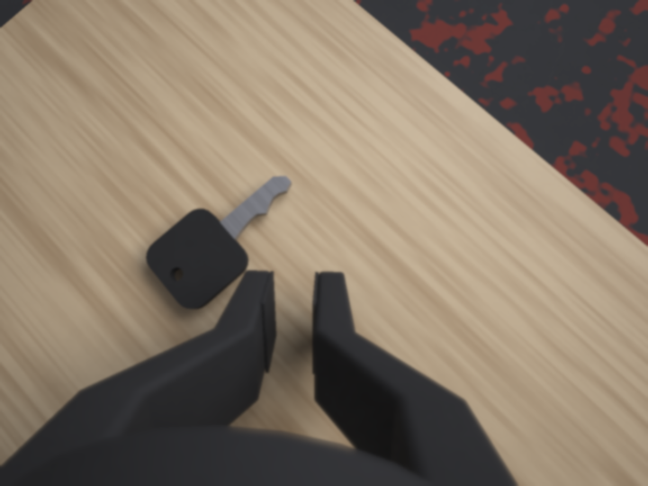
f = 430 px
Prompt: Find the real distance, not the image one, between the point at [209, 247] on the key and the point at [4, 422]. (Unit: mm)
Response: About 78mm apart.

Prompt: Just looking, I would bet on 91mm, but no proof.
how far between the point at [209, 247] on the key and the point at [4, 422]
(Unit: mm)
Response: Roughly 78mm in a straight line.

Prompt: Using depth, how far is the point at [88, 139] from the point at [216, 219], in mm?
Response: It's about 53mm.

